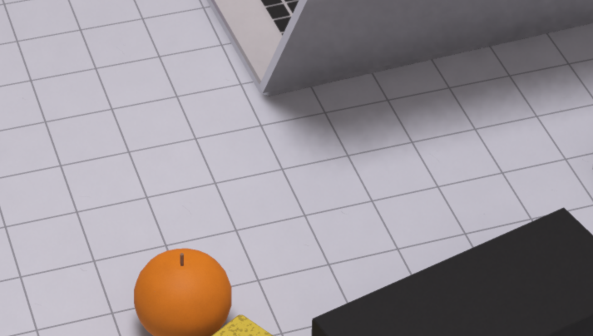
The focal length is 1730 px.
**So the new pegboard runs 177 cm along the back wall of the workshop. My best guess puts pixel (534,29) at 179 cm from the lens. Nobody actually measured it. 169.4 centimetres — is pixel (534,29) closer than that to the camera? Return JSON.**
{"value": true}

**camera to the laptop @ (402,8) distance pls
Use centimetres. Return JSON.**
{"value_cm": 130.6}

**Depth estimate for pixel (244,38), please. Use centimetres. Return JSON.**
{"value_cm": 143.6}

